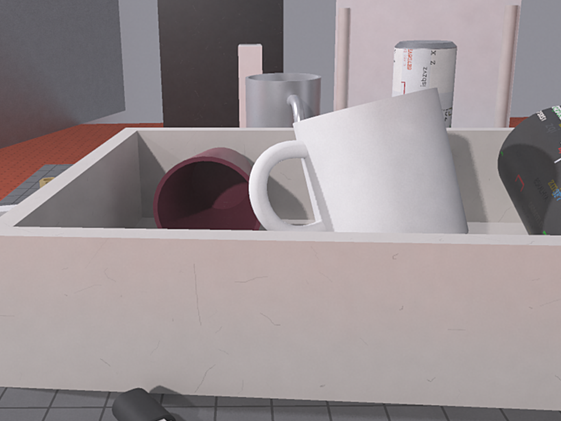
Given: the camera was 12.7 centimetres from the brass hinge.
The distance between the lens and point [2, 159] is 372.2 centimetres.
